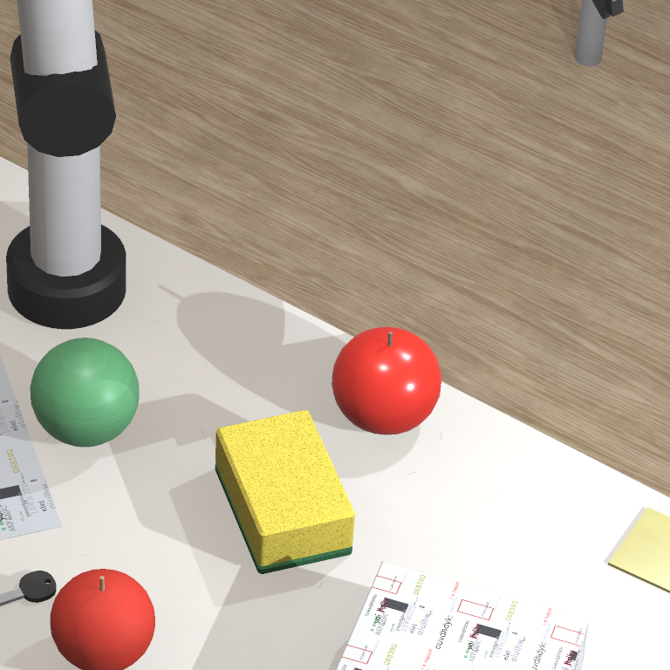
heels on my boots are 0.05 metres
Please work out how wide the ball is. Around 0.07 metres
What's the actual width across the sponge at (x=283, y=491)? Around 0.07 metres
